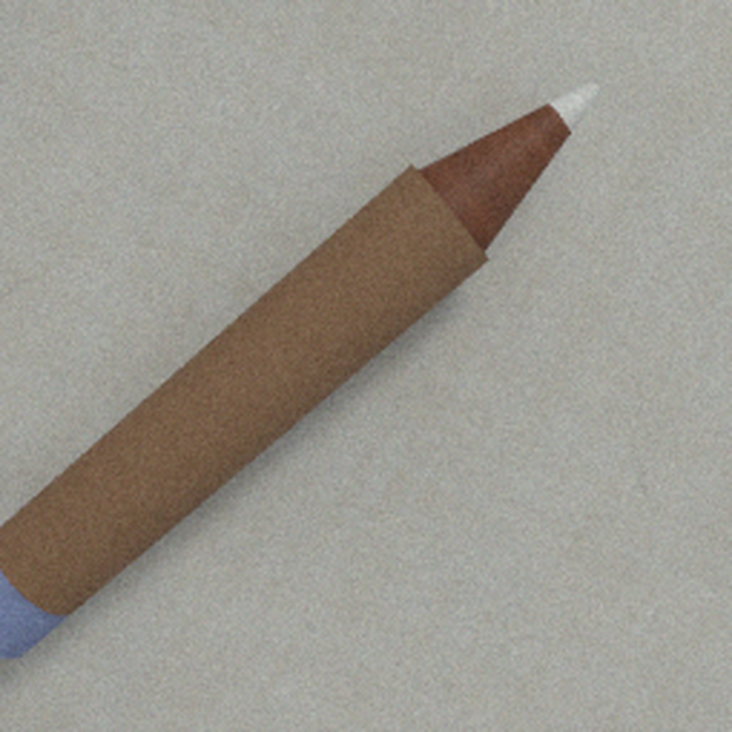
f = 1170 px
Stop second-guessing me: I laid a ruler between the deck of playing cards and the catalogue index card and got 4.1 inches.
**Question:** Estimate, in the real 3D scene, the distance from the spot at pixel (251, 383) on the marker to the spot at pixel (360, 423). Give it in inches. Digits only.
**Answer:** 0.9

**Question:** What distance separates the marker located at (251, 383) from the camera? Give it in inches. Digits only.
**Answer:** 6

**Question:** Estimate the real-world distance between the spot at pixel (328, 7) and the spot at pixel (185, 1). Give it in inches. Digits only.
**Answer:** 0.7

